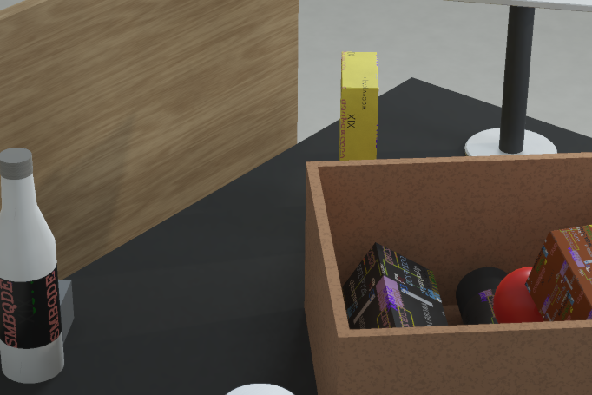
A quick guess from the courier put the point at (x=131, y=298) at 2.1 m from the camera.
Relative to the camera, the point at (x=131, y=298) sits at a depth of 1.7 m.
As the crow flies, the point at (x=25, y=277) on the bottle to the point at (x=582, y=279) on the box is 0.5 m.
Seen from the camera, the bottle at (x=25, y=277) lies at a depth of 1.5 m.
